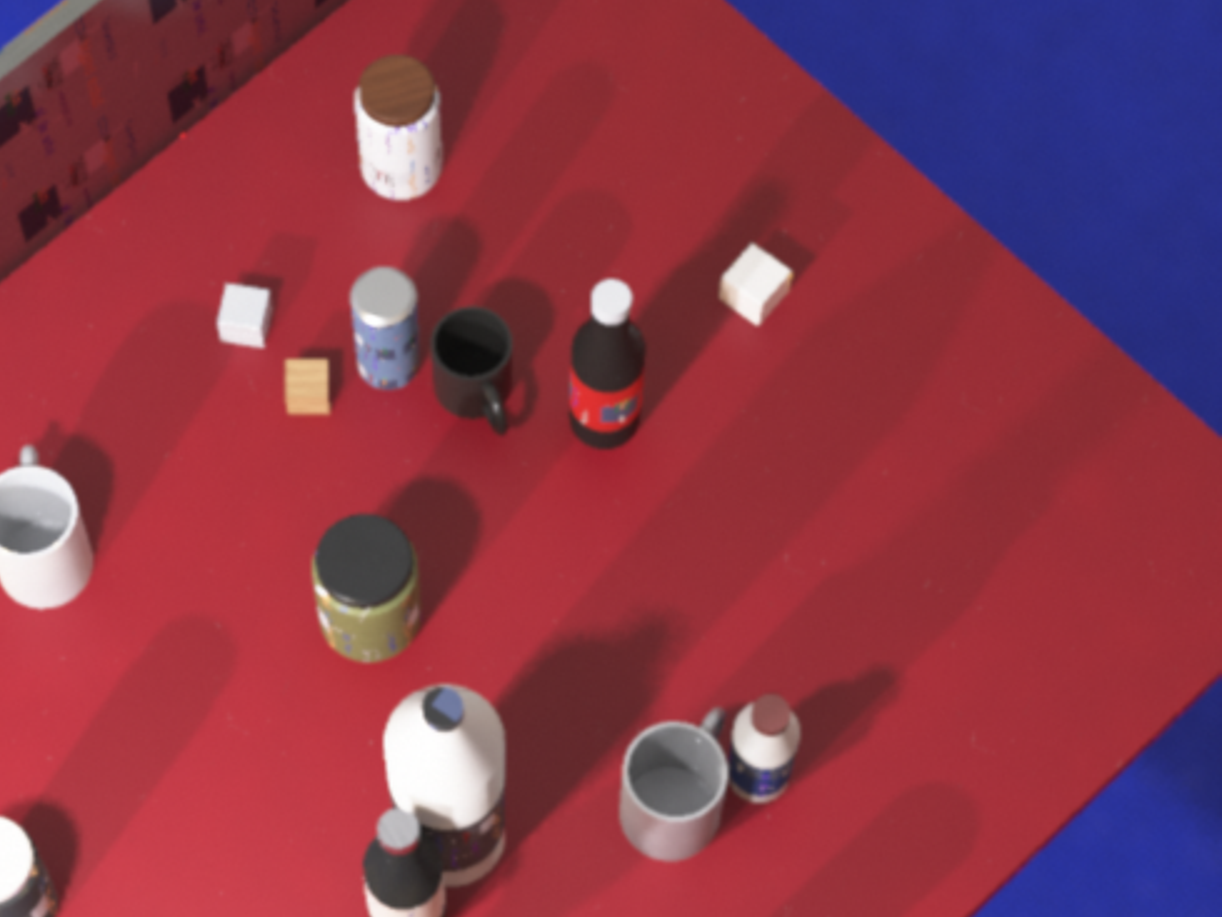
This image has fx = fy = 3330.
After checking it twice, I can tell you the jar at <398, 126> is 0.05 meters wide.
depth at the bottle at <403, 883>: 1.85 meters.
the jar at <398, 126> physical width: 0.05 meters.
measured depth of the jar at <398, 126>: 2.07 meters.
